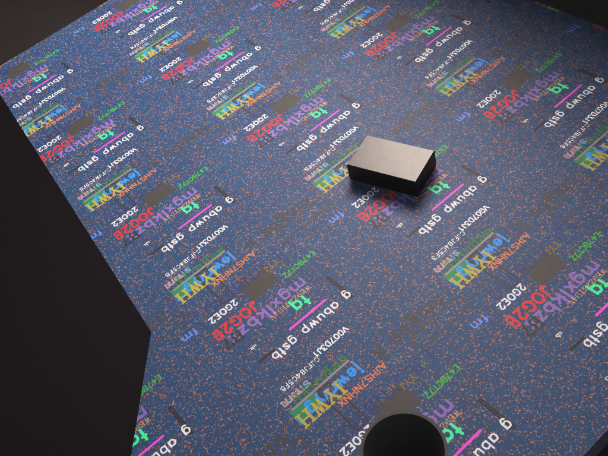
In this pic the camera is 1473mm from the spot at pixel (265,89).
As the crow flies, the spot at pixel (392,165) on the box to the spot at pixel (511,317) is 318mm.
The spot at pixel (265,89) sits 1473mm from the camera.
